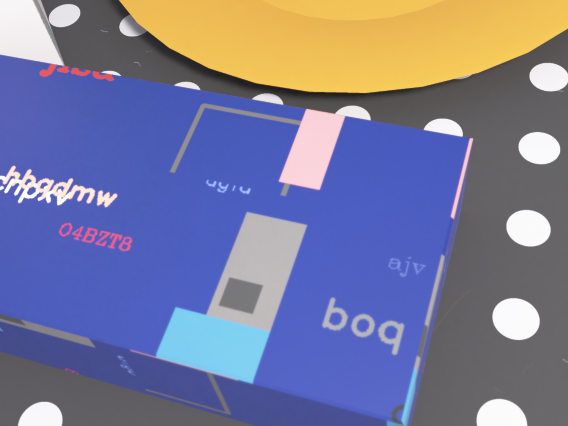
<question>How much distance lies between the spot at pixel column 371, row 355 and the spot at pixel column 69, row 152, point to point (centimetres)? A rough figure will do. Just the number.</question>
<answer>11</answer>
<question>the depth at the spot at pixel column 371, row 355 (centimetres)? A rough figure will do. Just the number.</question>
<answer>20</answer>
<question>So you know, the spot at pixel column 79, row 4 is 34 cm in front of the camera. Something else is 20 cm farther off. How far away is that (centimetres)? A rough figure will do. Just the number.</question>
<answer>54</answer>
